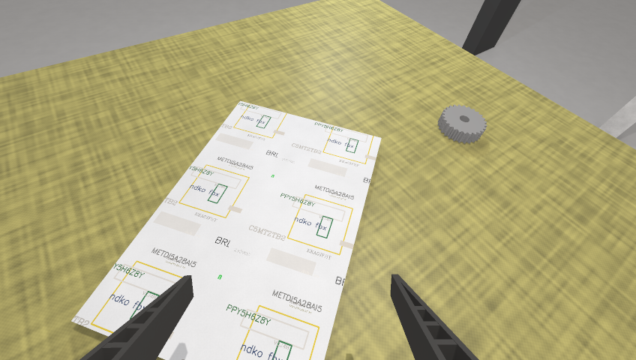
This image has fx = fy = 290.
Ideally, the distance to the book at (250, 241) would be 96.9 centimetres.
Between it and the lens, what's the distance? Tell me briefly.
Estimated at 20.6 centimetres.

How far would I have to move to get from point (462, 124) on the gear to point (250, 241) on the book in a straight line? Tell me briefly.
Roughly 23.5 centimetres in a straight line.

